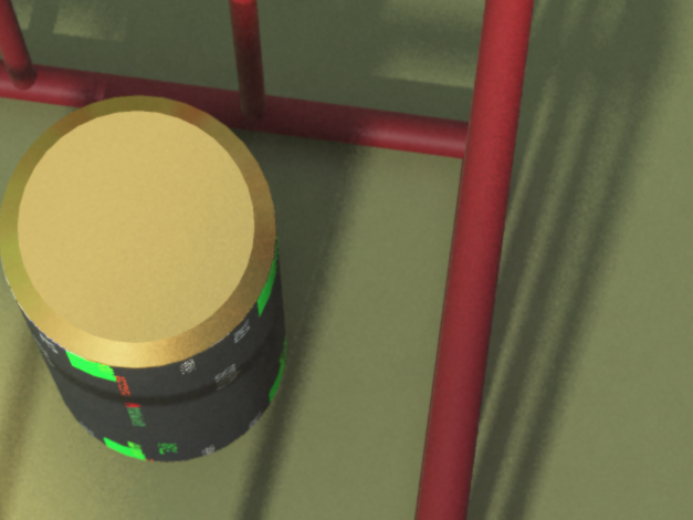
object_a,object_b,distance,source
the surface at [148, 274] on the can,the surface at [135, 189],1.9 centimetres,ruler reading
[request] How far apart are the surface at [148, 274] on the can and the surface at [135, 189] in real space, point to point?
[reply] 1.9 centimetres.
